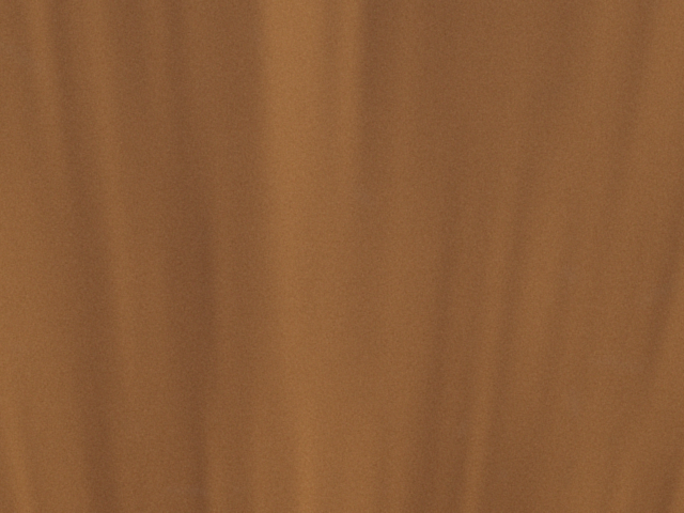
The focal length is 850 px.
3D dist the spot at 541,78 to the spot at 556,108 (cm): 0.2
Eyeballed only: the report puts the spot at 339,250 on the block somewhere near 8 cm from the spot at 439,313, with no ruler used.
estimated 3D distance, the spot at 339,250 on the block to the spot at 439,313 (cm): 0.7
